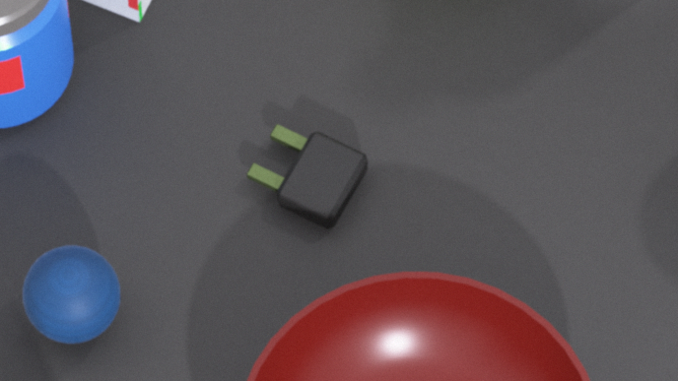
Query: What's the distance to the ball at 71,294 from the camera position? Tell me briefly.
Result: 1.63 m from the camera.
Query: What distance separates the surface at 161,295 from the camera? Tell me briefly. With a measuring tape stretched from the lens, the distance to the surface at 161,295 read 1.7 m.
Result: The stated value is 1.7 m.
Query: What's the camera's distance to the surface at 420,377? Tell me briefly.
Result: 1.68 m from the camera.
